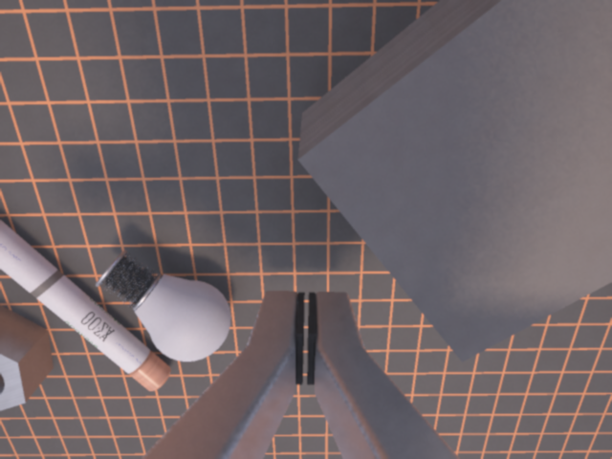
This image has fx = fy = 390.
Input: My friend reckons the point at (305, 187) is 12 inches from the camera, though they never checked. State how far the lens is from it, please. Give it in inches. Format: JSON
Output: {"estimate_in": 4.8}
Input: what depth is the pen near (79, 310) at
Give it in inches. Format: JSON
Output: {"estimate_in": 5.2}
